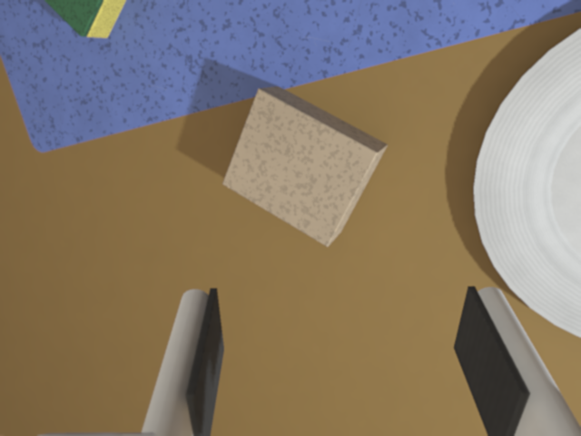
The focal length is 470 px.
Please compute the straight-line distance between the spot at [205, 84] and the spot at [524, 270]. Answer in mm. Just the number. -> 298
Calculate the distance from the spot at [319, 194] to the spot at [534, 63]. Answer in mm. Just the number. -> 171
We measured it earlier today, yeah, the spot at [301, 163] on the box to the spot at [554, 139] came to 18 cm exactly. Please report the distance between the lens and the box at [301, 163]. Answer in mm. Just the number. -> 369
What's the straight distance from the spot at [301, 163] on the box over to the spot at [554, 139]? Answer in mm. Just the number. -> 180
